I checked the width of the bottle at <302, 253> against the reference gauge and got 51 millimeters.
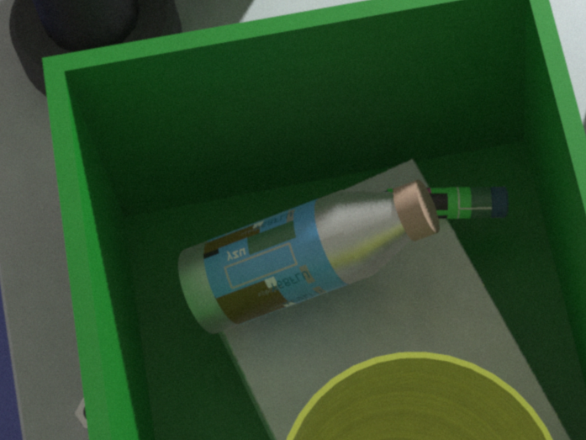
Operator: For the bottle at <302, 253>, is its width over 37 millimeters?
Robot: Yes.
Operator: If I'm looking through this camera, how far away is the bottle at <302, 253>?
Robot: The camera is 1046 millimeters from the bottle at <302, 253>.
